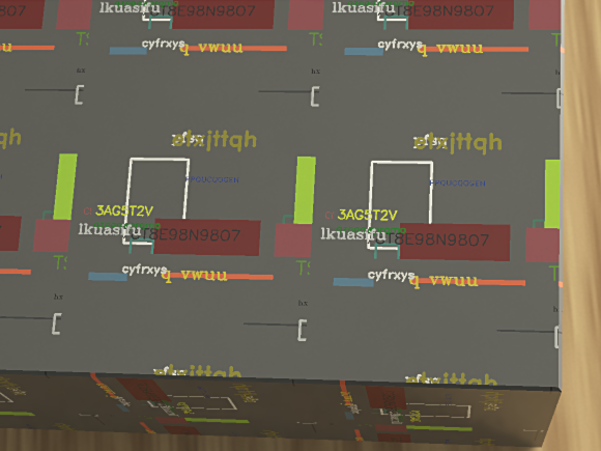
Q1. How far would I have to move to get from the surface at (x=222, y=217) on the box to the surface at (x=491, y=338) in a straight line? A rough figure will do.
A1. 7 cm

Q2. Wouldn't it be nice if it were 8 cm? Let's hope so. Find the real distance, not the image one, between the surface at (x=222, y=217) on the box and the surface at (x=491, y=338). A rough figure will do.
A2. 7 cm

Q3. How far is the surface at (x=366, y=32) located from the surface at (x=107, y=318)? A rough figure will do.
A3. 9 cm

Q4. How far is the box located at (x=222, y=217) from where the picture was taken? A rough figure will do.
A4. 32 cm

